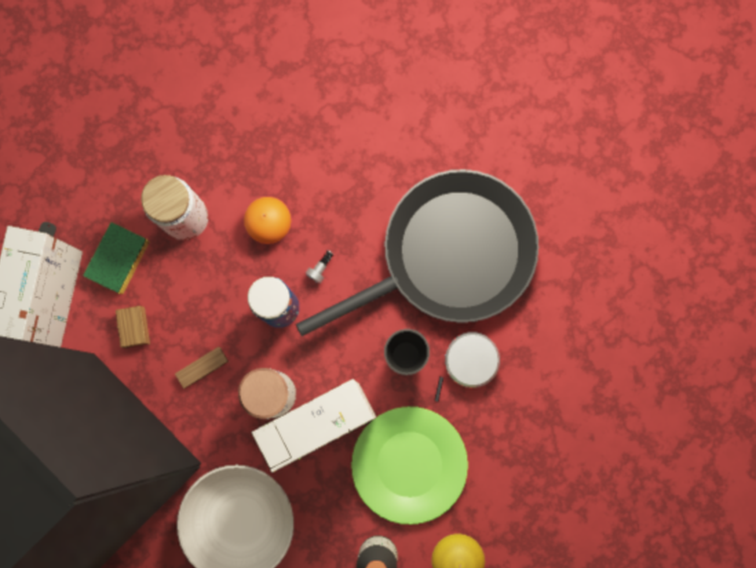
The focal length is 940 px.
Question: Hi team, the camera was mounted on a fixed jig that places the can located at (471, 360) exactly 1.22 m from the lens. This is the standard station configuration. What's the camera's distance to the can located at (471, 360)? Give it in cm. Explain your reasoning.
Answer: Depth = 122.0 cm (from the question)
So the depth is 122.0 cm.
